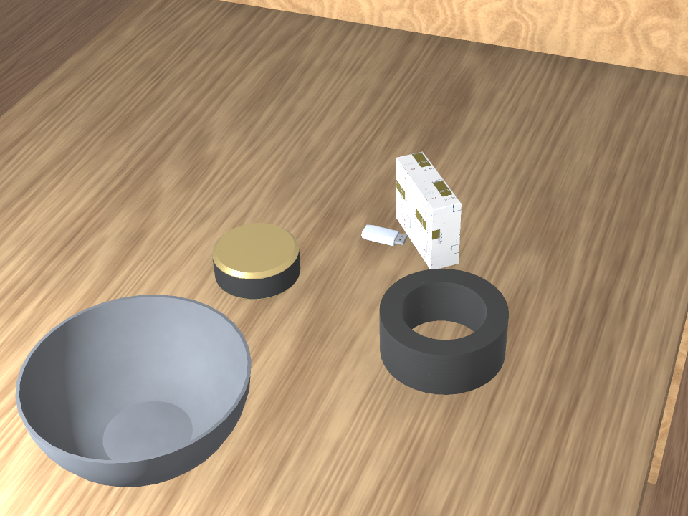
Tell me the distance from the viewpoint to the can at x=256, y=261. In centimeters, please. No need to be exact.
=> Depth: 105 cm.
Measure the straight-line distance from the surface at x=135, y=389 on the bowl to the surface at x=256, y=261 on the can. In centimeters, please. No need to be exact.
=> They're about 17 cm apart.
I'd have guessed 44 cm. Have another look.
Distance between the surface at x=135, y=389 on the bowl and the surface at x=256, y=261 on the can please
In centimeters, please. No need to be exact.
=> Around 17 cm, point to point.
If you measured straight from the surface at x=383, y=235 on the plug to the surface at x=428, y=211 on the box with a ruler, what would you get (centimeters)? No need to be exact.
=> Estimated: 8 cm.
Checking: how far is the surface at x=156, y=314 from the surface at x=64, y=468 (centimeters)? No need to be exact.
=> Estimated: 17 cm.
